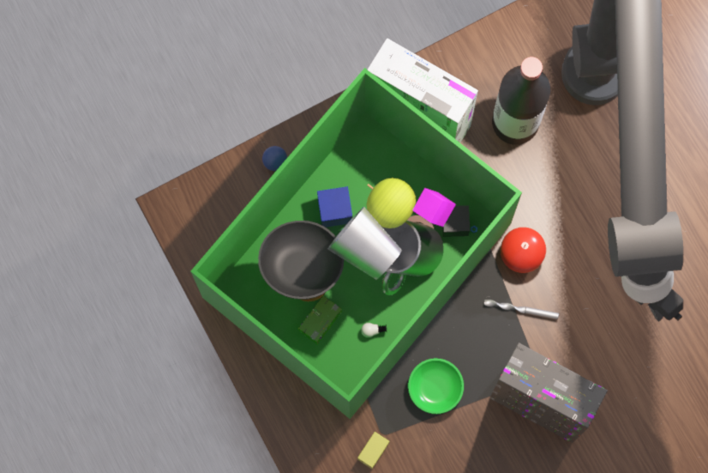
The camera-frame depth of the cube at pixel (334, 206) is 306 centimeters.
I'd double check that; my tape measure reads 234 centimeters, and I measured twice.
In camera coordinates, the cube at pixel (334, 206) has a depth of 234 centimeters.
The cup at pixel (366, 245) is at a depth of 220 centimeters.
